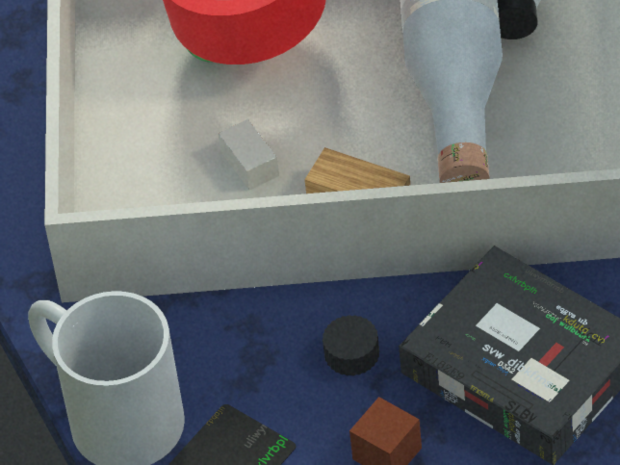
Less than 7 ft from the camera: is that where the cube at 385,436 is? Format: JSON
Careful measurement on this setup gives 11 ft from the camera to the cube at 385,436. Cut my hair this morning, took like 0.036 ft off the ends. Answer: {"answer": false}
